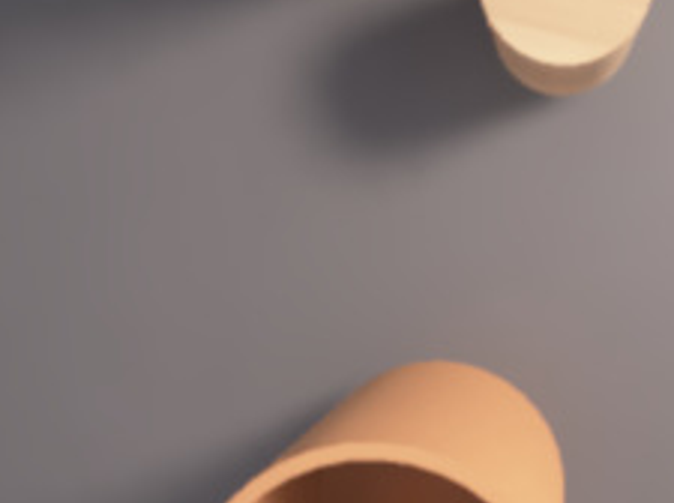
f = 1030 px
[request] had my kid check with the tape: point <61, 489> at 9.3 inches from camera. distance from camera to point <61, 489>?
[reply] 9.3 inches
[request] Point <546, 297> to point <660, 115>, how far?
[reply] 1.7 inches
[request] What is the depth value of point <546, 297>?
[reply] 8.4 inches
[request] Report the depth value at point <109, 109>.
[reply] 9.1 inches
